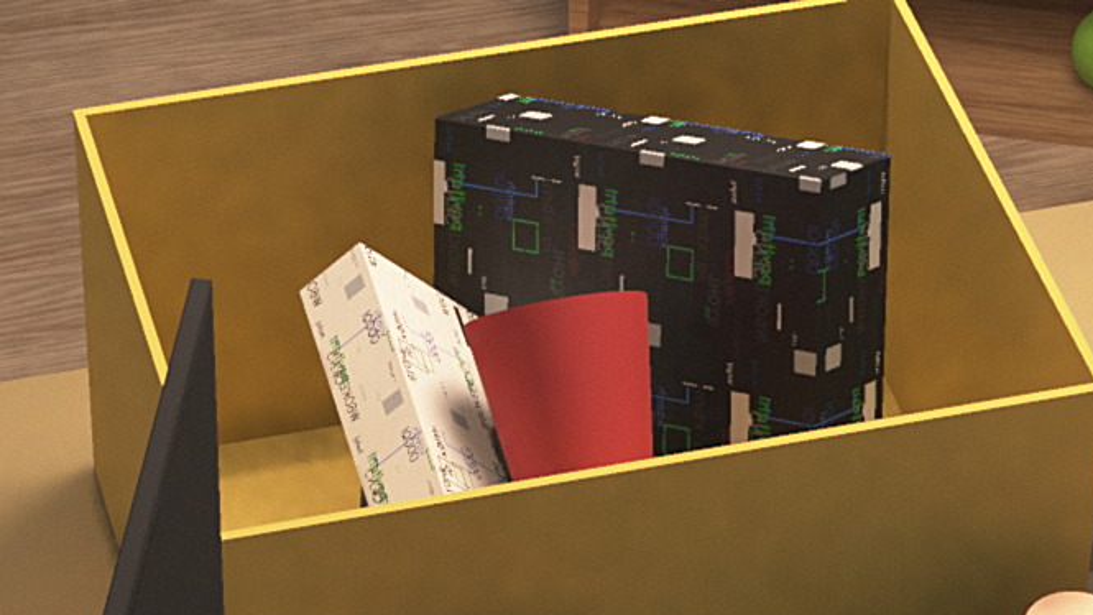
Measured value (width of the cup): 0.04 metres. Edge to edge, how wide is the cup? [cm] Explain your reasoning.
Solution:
True size ~ 4.0 cm (your figure)
There's nothing to calculate: the width is 4.0 cm.
